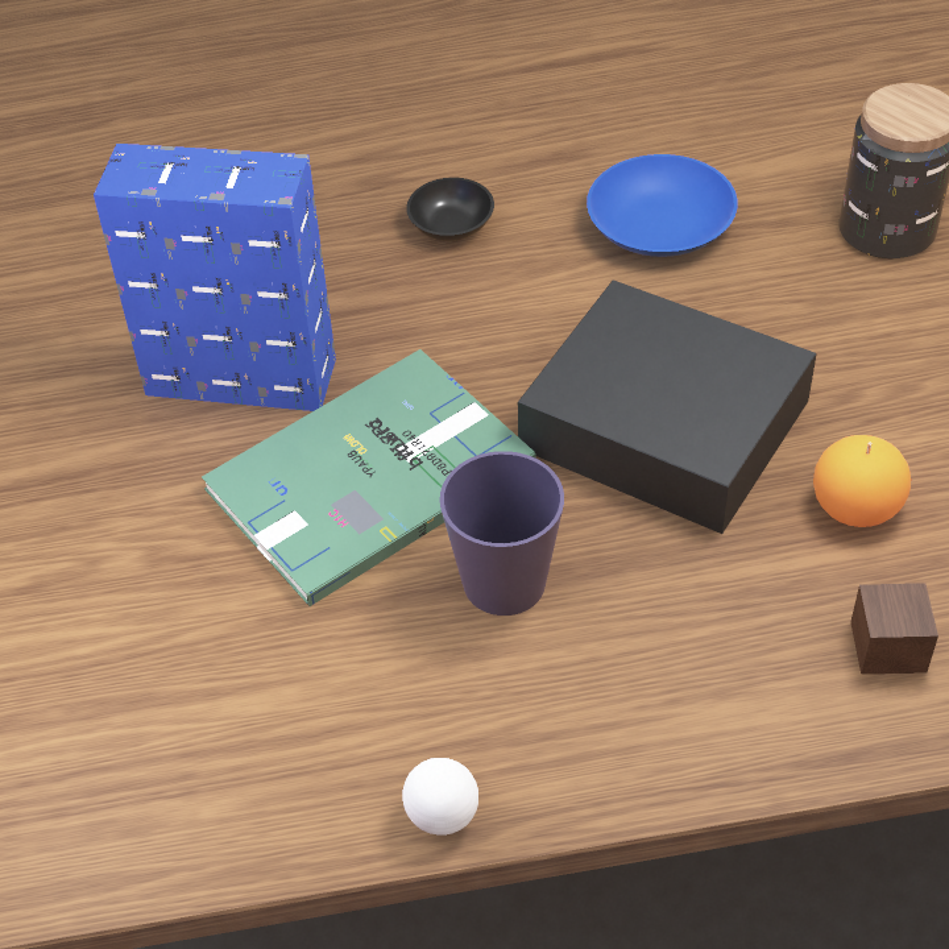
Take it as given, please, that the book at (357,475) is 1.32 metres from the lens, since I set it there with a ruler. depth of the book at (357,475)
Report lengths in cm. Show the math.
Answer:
Depth = 132.0 cm (from the question)
No estimate is needed, so the answer is 132.0 cm.
